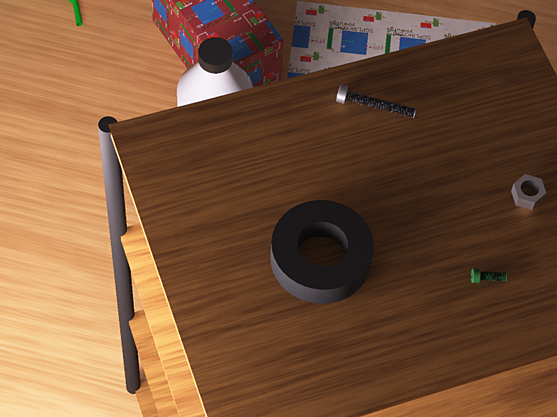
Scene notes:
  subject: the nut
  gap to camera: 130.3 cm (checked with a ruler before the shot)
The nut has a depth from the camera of 130.3 cm.
